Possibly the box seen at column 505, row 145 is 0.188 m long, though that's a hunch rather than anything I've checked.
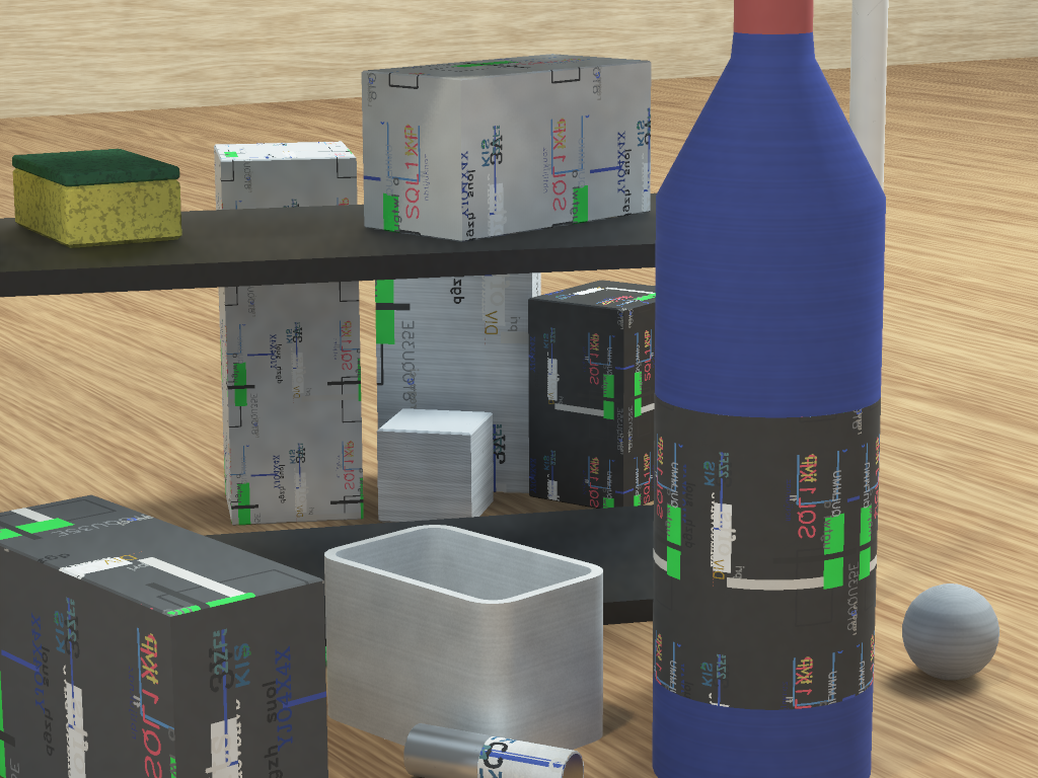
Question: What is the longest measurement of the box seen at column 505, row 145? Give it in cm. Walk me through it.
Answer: Distance from the camera: about 120.7 cm
Endpoints: (363, 160), (650, 135)
Apparent span = sqrt((650 - 363)^2 + (160 - 135)^2) = 288 px
Focal length: about 2450 px
True span = distance from the camera * apparent span / focal length = 120.7 * 288 / 2450 = 14.2 cm
